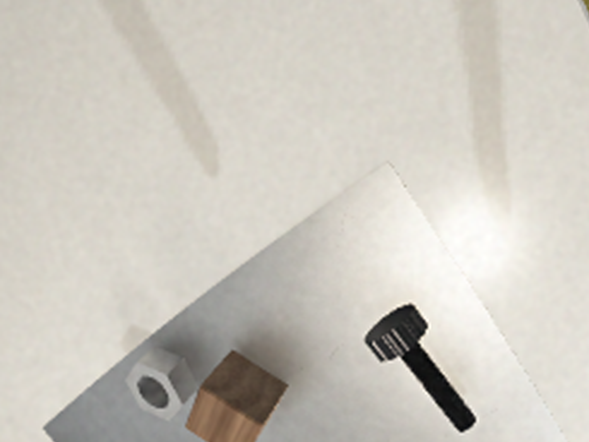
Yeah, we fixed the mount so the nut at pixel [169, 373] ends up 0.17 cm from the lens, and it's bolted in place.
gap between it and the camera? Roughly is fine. That 0.17 cm doesn't fit this picture. I'd estimate 24 cm.
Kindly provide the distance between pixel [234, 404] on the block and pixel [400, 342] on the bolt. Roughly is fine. 8 cm.
